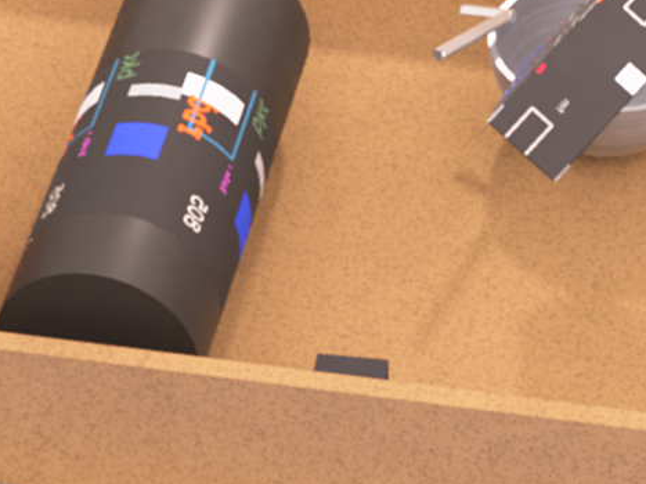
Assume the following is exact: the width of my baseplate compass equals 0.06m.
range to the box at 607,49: 1.61m
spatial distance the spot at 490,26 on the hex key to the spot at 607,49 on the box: 0.21m
